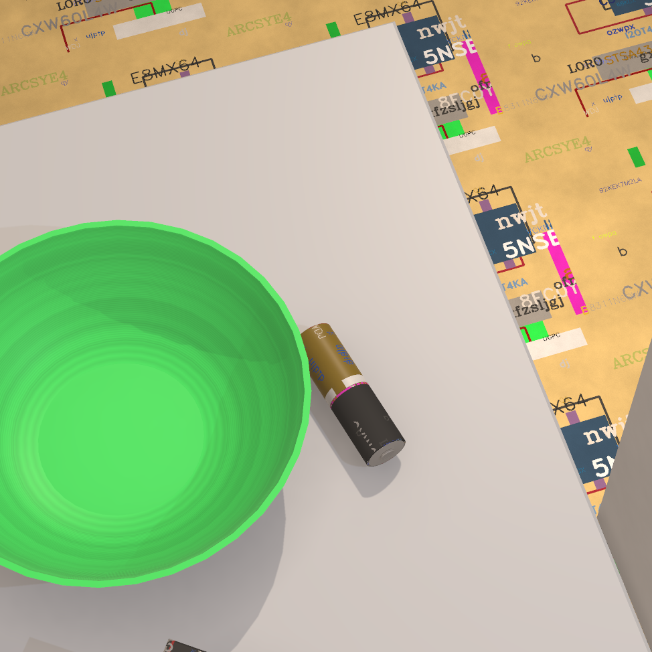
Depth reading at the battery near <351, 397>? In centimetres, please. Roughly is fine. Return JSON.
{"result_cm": 84}
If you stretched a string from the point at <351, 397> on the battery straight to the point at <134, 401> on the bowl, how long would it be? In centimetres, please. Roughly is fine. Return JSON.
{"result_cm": 10}
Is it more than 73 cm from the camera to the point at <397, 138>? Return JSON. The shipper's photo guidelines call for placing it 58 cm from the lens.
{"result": true}
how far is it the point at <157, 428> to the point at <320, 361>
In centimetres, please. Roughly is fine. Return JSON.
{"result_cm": 8}
